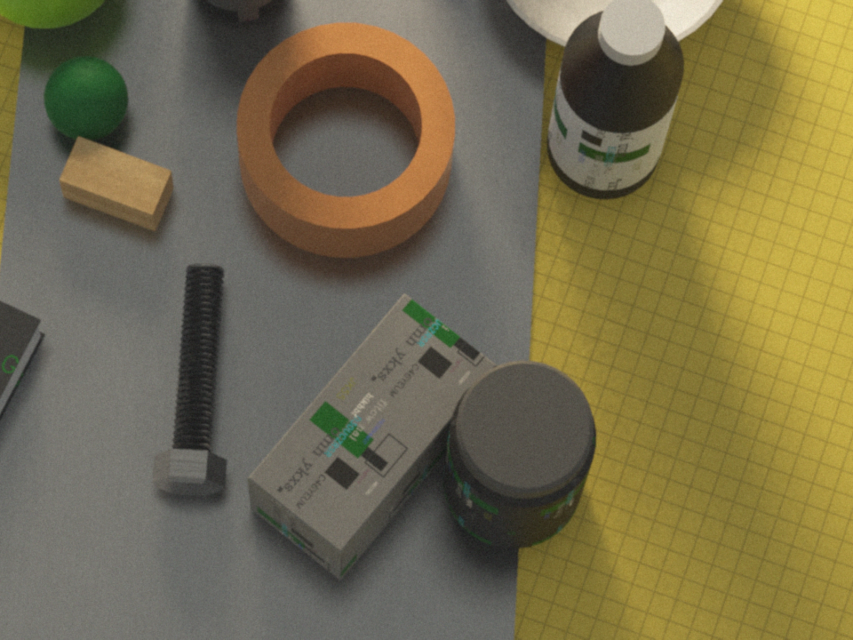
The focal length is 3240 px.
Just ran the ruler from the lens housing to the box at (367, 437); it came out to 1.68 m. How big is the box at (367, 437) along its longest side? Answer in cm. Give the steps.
Distance from the camera ≈ 168.0 cm (as stated)
Edges: (287, 537), (456, 333)
Apparent size = √((456 − 287)² + (537 − 333)²) = 265 px
True size = distance from the camera × apparent size / focal length = 168.0 × 265 / 3240 = 13.7 cm
